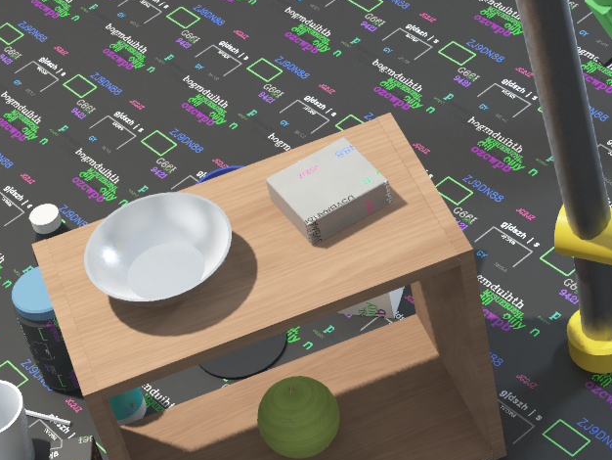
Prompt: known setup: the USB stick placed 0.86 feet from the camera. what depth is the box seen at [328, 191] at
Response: Somewhere near 5.3 feet.

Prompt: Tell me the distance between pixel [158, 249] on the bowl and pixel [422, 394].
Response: About 1.1 feet.

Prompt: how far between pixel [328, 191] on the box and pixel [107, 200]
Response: That's roughly 1.9 feet.

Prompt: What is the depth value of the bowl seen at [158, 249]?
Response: It's about 5.4 feet away.

